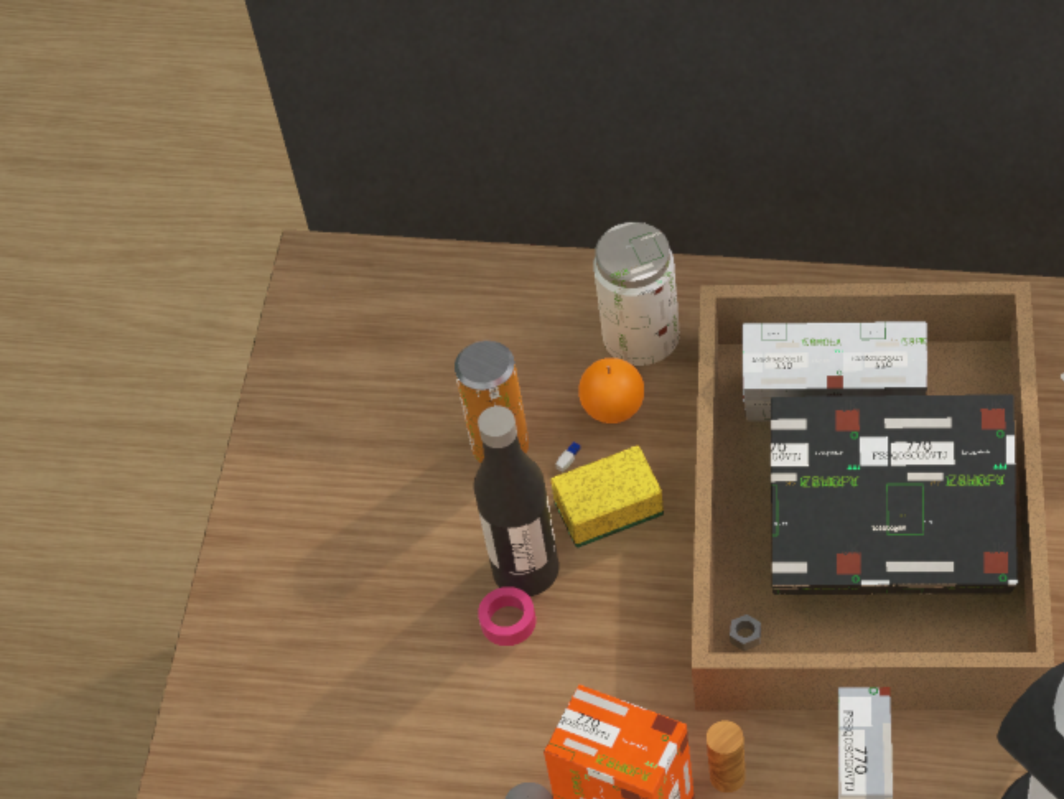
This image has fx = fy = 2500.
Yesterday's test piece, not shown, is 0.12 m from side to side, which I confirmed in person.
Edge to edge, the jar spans 0.07 m.
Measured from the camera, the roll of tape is 2.2 m away.
